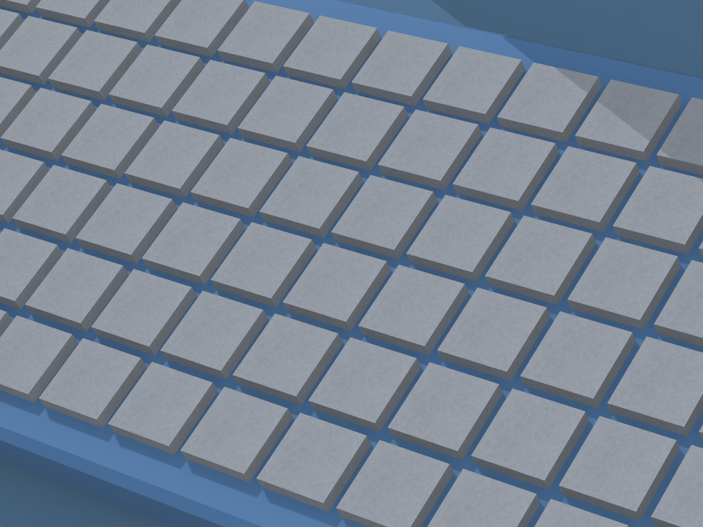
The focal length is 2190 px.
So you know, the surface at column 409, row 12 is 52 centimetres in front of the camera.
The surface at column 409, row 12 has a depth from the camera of 52 centimetres.
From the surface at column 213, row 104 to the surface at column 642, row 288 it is 12 centimetres.
